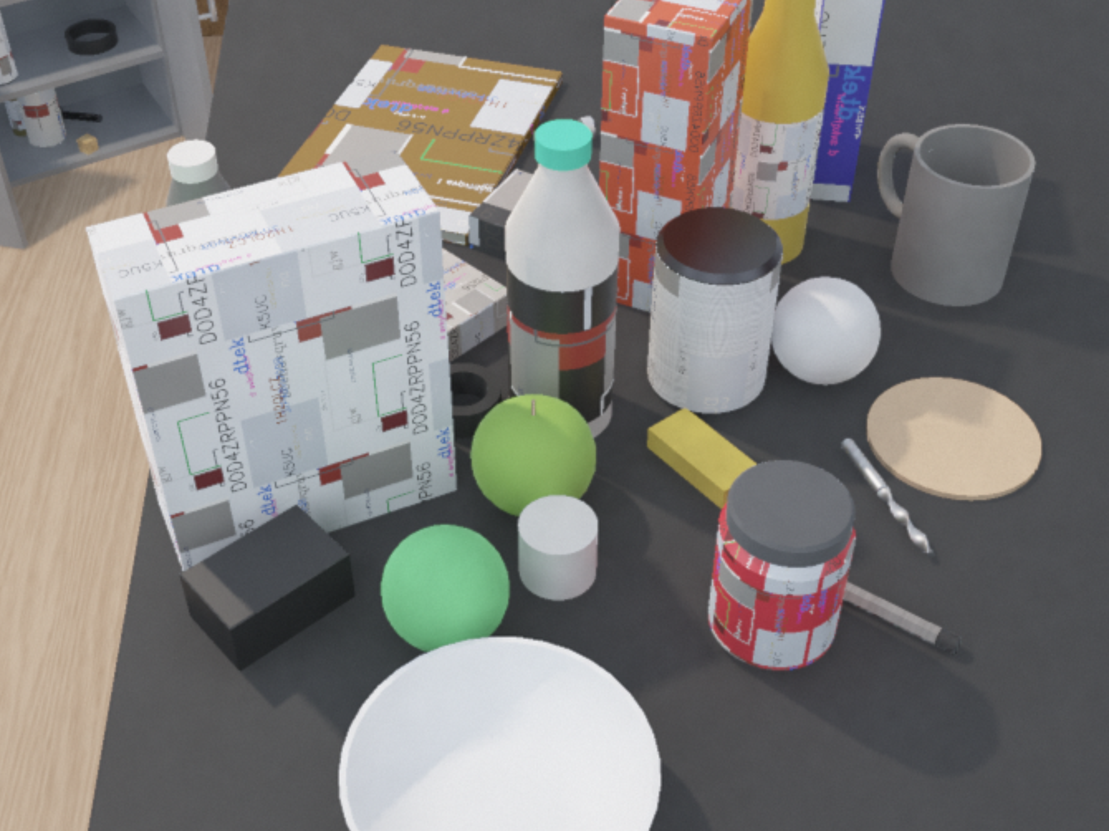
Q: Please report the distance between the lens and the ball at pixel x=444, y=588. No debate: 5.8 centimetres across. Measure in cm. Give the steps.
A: Actual size ≈ 5.8 cm (from the question)
Edge pixels: (383, 600), (505, 570)
Apparent size = sqrt((505 - 383)^2 + (600 - 570)^2) = 126 px
Focal length ≈ 1420 px
Distance from the camera = focal length * actual size / apparent size = 1420 * 5.8 / 126 = 65.4 cm
